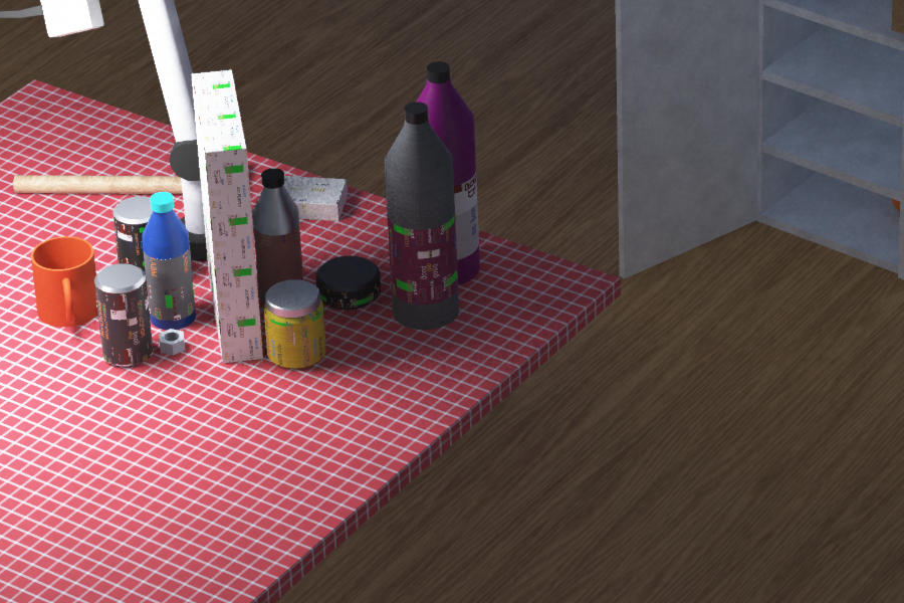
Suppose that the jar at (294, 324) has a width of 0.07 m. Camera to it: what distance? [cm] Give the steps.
Actual size ≈ 7.0 cm (as stated)
Edge pixels: (266, 326), (324, 322)
Apparent size = √((324 − 266)² + (326 − 322)²) = 58 px
Focal length ≈ 3670 px
Depth = focal length × actual size / apparent size = 3670 × 7.0 / 58 = 442.9 cm
